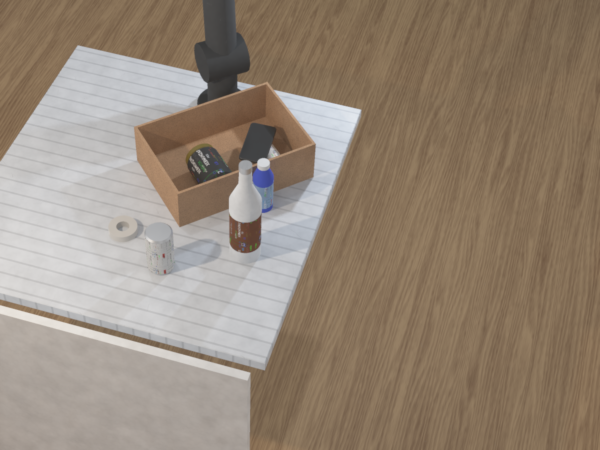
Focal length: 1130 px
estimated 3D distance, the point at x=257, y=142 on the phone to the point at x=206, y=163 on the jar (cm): 16
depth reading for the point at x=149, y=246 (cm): 262
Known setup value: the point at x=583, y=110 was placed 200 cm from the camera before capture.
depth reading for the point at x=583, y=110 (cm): 200
